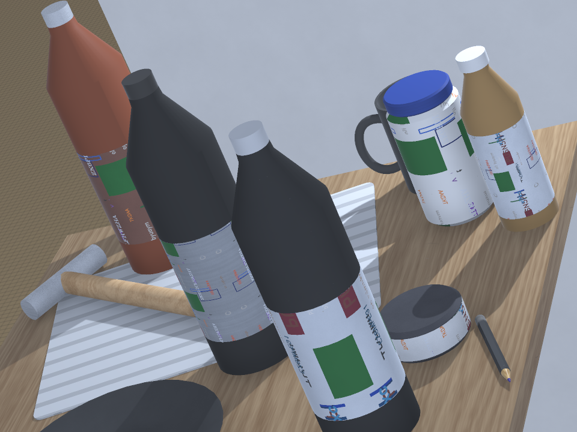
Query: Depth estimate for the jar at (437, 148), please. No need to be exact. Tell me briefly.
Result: Somewhere near 2.1 meters.
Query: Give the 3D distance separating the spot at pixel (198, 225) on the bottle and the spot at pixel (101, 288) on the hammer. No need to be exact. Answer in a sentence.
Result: I get 0.3 meters.
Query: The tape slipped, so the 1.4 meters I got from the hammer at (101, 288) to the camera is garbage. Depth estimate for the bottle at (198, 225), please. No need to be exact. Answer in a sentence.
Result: It's 1.9 meters away.
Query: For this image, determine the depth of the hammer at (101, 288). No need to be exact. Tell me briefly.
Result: Depth: 2.3 meters.
